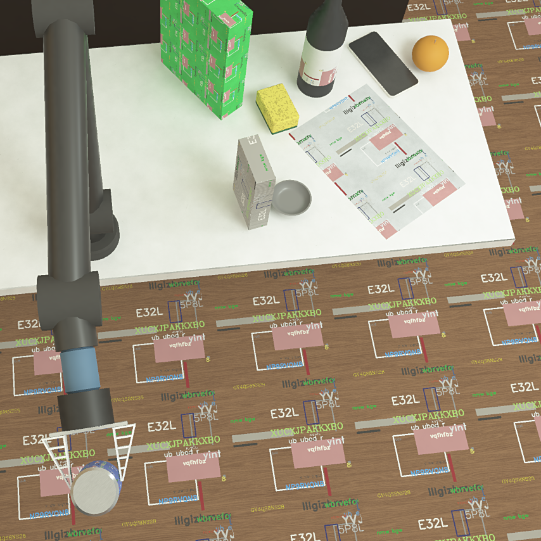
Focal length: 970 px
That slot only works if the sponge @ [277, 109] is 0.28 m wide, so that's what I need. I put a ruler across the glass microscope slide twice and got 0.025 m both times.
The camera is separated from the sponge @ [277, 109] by 1.92 m.
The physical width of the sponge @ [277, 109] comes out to 0.06 m.
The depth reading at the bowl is 1.88 m.
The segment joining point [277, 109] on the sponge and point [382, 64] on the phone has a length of 0.27 m.
